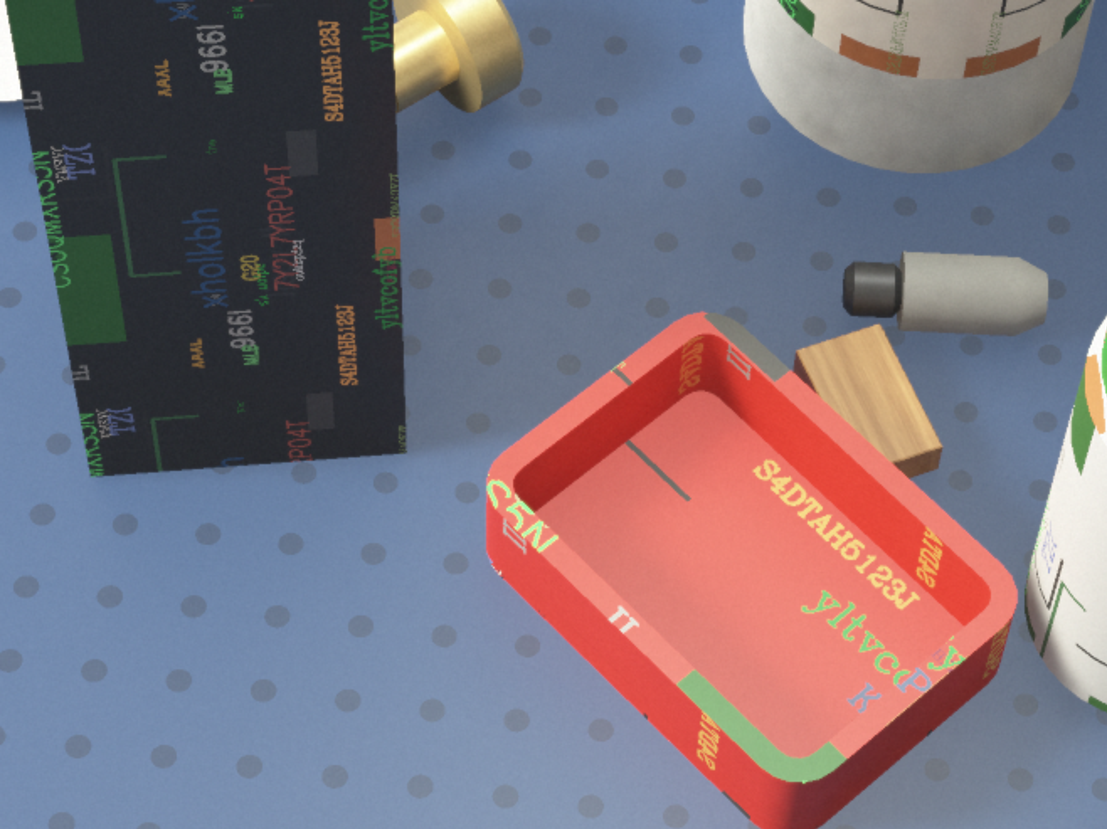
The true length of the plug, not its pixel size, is 5 centimetres.
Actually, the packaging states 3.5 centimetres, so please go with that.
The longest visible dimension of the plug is 3.5 centimetres.
